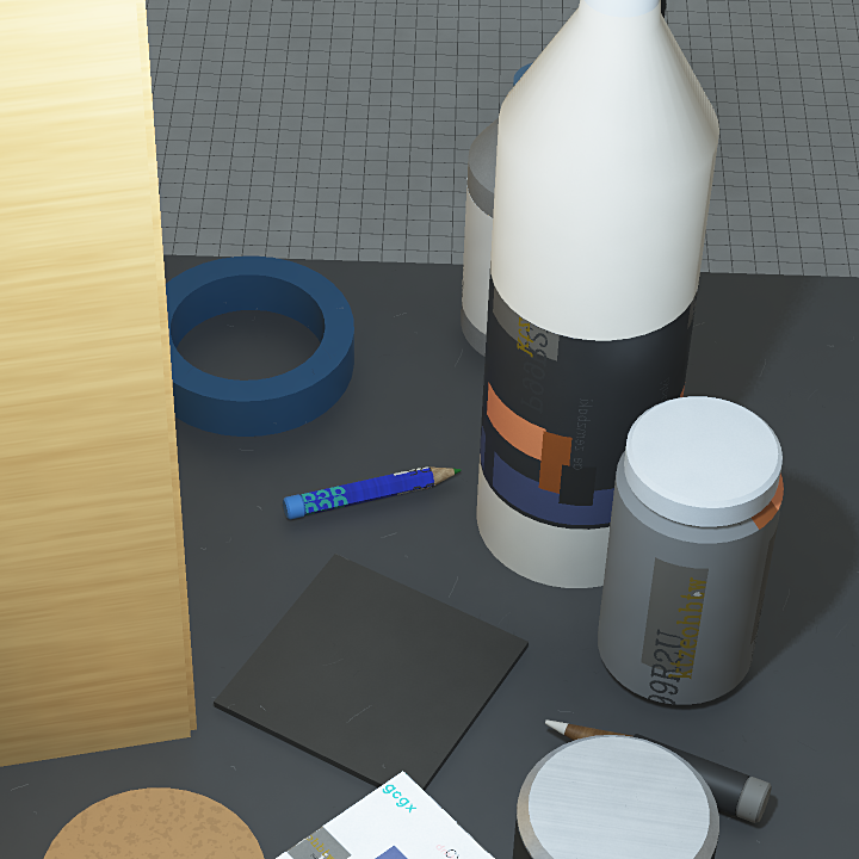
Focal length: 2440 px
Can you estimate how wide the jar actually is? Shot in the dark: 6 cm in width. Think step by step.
Distance from the camera ≈ 100.9 cm
Endpoints: (608, 540), (769, 560)
Apparent span = √((769 − 608)² + (560 − 540)²) = 162 px
True span = distance from the camera × apparent span ÷ focal length = 100.9 × 162 ÷ 2440 = 6.7 cm
